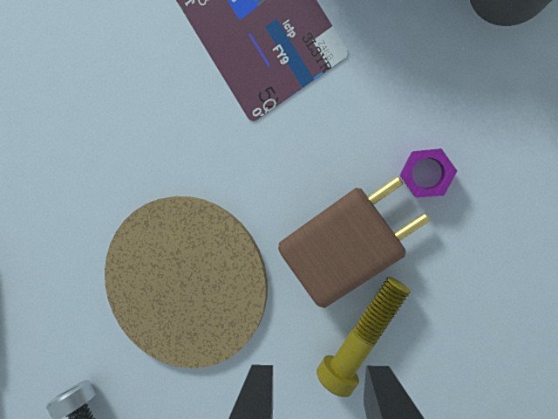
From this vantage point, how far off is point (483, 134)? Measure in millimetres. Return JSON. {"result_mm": 174}
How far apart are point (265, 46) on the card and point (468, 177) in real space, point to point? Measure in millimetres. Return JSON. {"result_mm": 107}
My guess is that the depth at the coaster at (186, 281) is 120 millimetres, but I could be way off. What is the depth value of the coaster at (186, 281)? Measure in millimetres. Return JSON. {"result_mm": 209}
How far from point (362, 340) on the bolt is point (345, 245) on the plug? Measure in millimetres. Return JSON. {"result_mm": 42}
